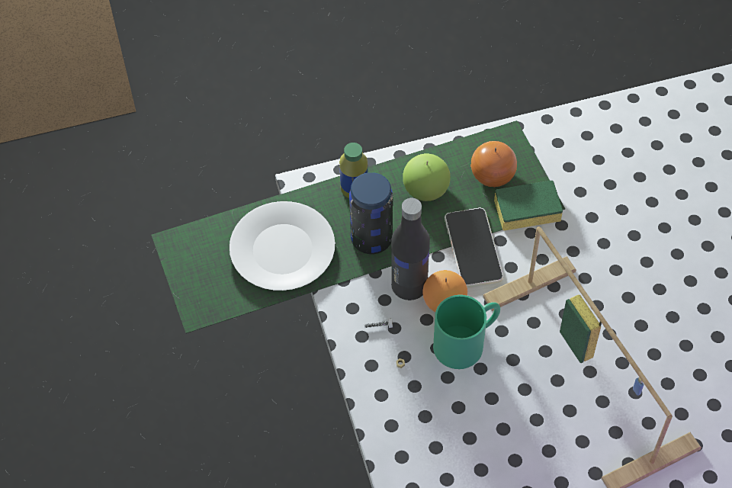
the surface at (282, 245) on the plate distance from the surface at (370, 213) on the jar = 0.2 metres
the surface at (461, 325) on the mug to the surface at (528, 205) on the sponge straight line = 0.25 metres
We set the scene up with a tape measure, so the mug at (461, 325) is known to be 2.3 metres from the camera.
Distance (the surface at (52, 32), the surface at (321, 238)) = 1.21 metres
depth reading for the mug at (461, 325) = 2.3 metres
